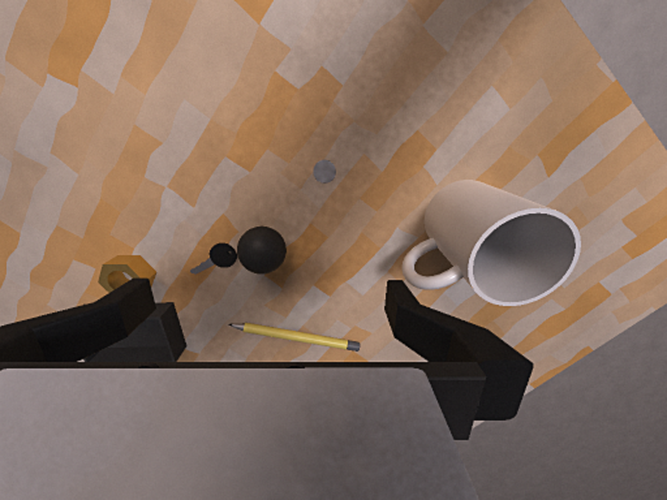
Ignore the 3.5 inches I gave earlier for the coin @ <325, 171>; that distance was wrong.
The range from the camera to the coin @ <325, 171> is 9.5 inches.
